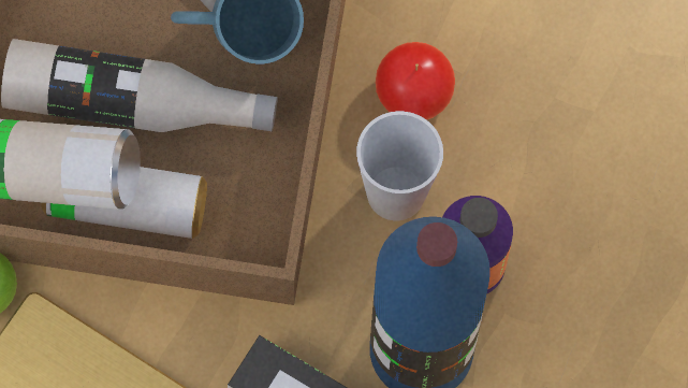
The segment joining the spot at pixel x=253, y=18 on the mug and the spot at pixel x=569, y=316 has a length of 37 cm.
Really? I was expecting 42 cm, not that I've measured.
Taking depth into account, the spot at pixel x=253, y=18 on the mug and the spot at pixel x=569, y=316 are 37 cm apart.
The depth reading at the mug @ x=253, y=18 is 264 cm.
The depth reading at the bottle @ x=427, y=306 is 233 cm.
